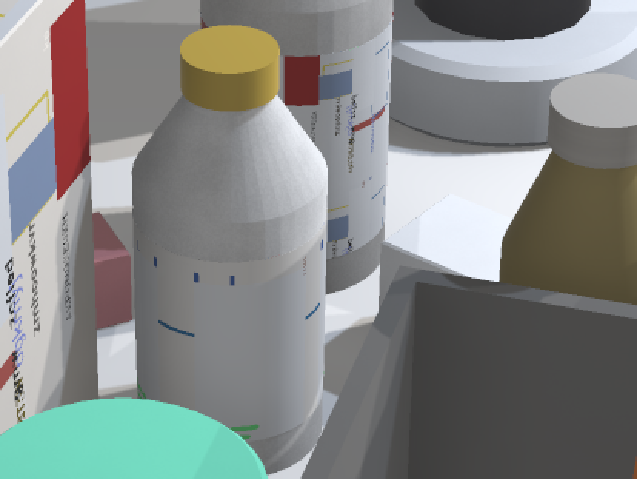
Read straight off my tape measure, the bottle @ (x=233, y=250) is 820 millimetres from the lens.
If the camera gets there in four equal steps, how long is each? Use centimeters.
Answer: 20.5 cm
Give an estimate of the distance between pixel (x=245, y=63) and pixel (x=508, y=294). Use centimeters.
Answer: about 11.8 cm
